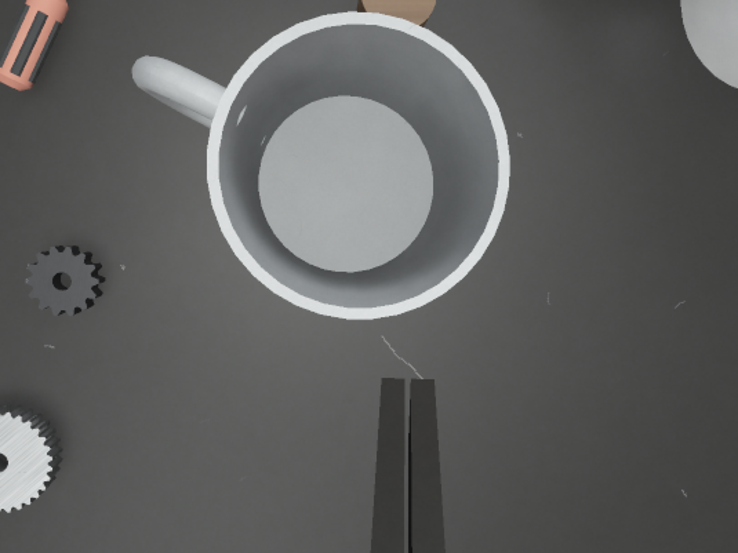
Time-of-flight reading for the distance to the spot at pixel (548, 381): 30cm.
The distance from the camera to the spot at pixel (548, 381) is 30cm.
